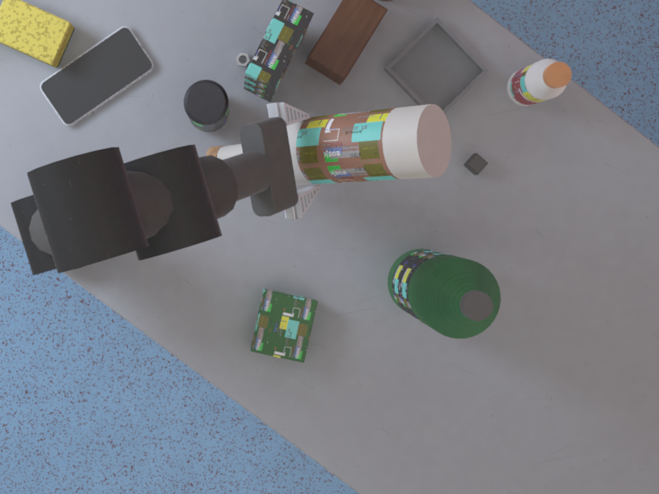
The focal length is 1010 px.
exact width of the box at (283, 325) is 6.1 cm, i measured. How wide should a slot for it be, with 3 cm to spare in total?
9.1 cm

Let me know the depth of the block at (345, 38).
106.5 cm

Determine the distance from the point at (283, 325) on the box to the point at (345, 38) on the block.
31.7 cm

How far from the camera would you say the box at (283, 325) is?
111.4 cm

